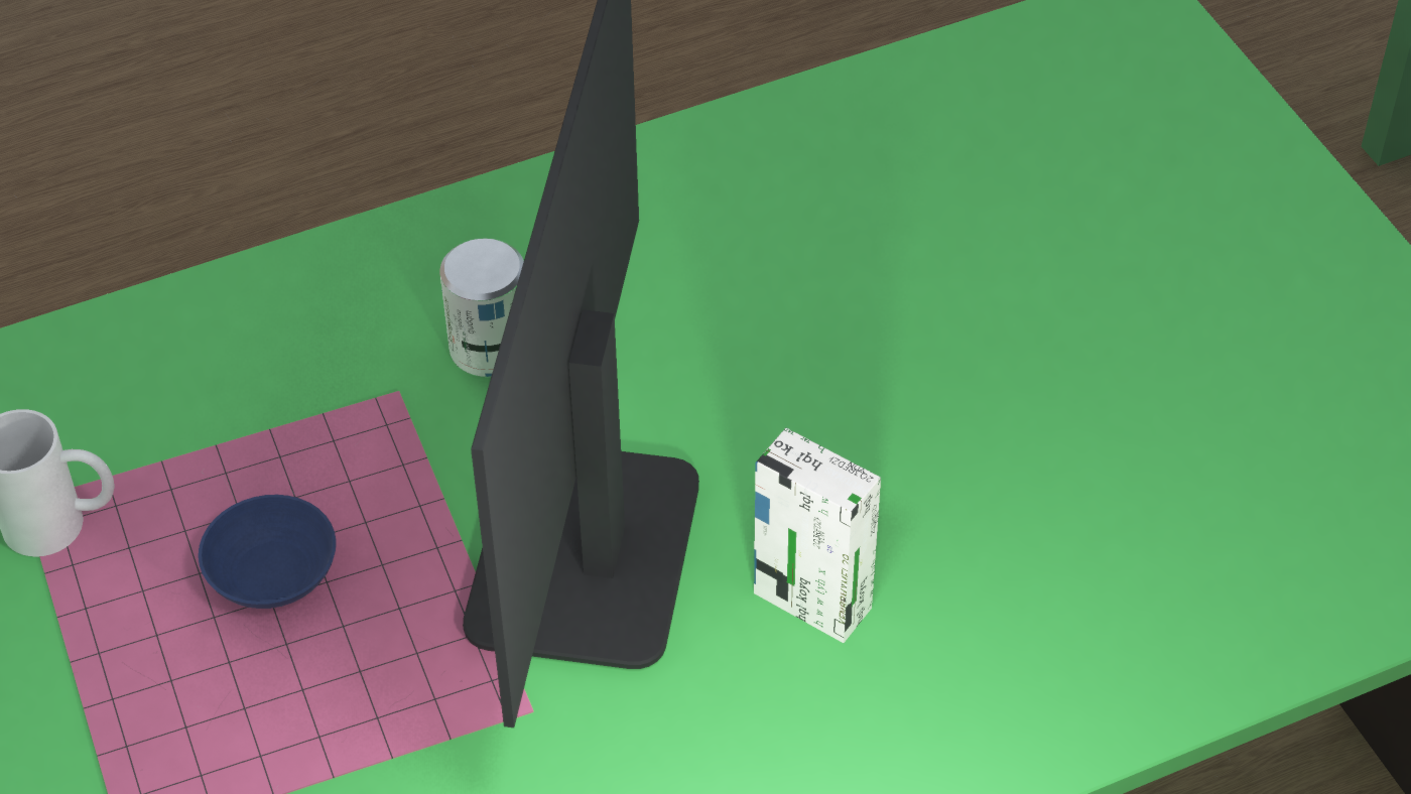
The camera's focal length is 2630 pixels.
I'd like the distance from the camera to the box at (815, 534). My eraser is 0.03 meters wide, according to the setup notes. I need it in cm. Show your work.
True span ~ 10.0 cm
Edge pixels: (755, 531), (876, 539)
Apparent span = sqrt((876 - 755)**2 + (539 - 531)**2) = 121 px
Depth = focal length * true span / apparent span = 2630 * 10.0 / 121 = 217.4 cm
